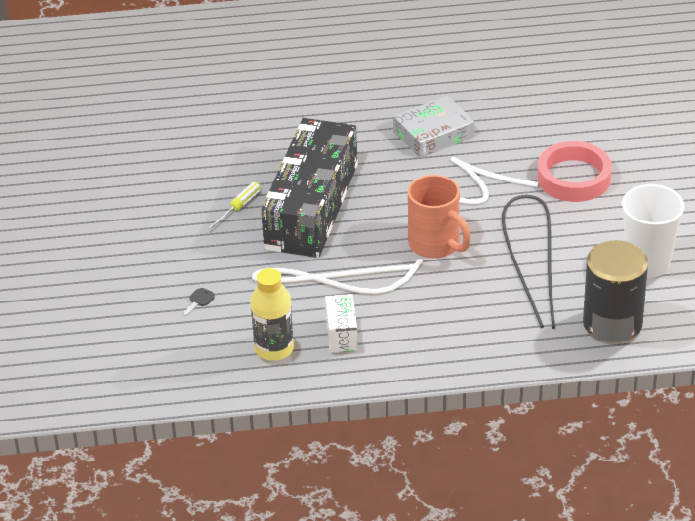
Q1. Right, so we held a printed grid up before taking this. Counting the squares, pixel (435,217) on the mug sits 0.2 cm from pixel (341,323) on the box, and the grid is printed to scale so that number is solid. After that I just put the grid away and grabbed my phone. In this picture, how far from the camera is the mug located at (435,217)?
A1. 2.67 m

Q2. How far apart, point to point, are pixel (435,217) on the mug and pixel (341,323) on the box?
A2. 0.2 cm can't be right. It looks like about 0.2 m.

